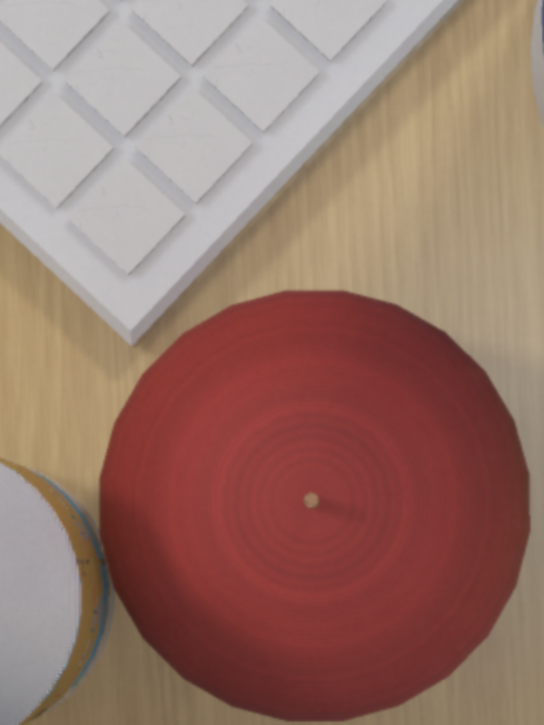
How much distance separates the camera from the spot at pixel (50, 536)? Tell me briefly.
I'd say 21.3 in.

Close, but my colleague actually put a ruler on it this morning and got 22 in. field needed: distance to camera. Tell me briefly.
The camera is 22 in from the spot at pixel (50, 536).

